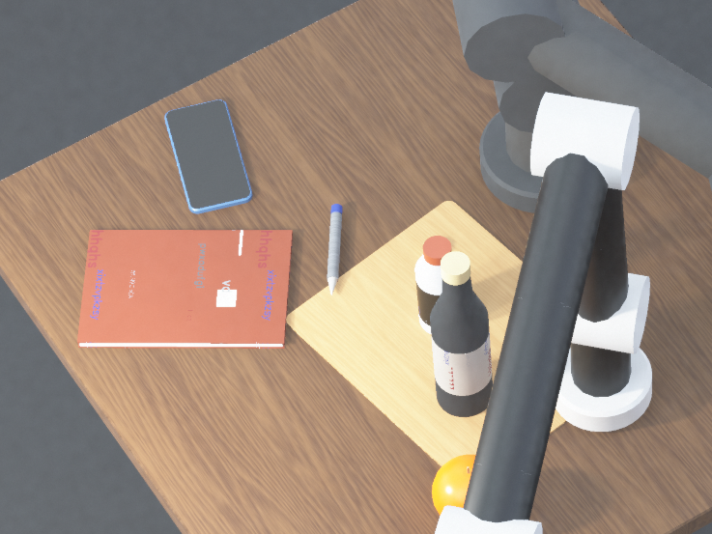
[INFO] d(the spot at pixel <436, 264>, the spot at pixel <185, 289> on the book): 0.3 m.
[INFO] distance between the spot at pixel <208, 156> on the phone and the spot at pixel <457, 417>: 0.45 m.
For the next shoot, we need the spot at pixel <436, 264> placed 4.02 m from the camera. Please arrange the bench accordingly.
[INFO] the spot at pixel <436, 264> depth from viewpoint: 4.1 m.
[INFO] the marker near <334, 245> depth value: 4.25 m.
